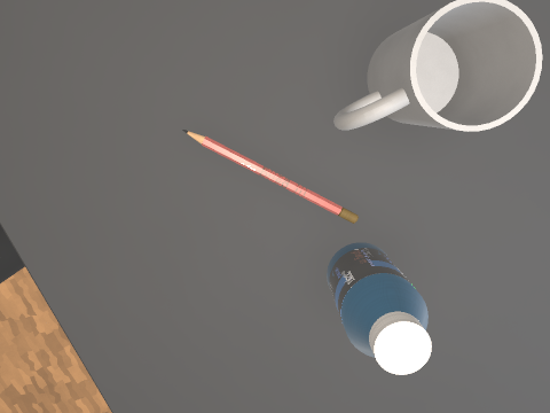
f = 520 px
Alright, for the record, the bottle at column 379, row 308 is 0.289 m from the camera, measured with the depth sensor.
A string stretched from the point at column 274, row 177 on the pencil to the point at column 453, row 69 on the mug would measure 0.143 m.
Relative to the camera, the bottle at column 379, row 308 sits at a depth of 0.289 m.
